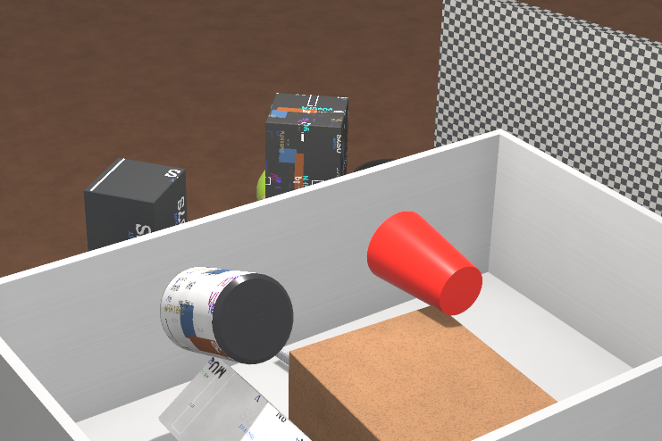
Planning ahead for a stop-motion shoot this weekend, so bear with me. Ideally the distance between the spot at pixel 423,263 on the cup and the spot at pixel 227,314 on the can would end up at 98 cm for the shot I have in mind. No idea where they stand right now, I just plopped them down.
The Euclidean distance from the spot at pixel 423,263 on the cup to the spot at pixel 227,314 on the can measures 22.7 cm.
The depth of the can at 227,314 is 111.3 cm.
